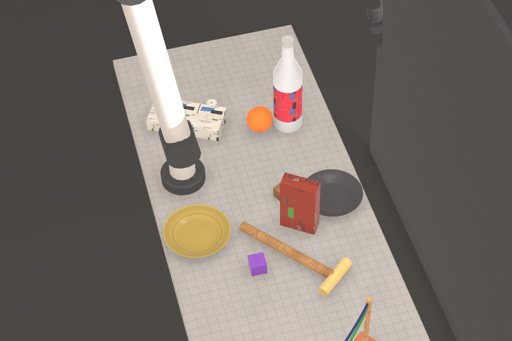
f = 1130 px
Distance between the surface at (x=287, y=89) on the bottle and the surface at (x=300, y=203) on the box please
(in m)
Close to 0.34 metres.
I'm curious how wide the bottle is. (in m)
About 0.07 metres.
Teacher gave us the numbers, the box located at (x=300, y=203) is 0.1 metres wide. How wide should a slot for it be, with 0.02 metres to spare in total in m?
That would be 0.12 metres.
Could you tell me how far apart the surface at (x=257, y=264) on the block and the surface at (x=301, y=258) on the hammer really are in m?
Straight line: 0.11 metres.
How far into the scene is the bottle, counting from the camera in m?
It's 2.95 metres away.
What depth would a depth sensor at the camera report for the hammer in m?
The camera is 2.76 metres from the hammer.
